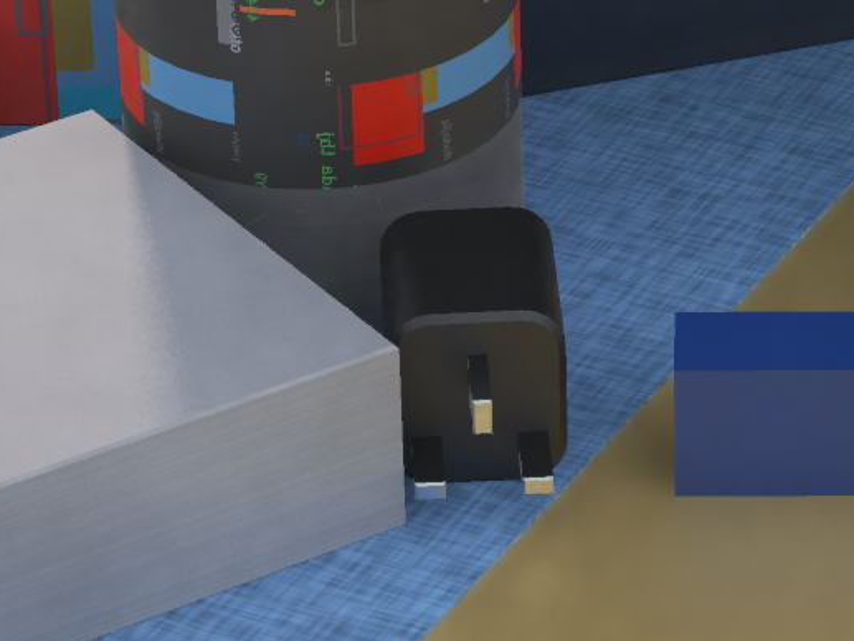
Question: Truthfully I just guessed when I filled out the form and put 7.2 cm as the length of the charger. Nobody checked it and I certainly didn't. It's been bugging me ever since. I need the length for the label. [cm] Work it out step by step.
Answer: Depth ≈ 110.9 cm
Edges: (467, 208), (481, 479)
Apparent size = √((481 - 467)² + (479 - 208)²) = 271 px
Focal length ≈ 5320 px
Physical size = depth · apparent size / focal length = 110.9 · 271 / 5320 = 5.6 cm
